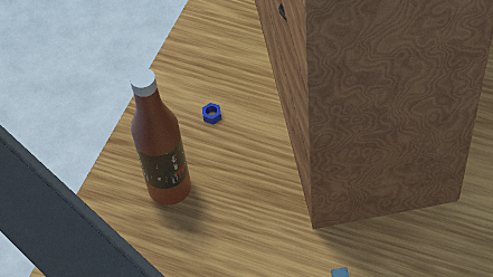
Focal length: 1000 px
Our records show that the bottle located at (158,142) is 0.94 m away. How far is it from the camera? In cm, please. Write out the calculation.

Distance = 94.0 cm (as stated)
No estimate is needed, so the answer is 94.0 cm.
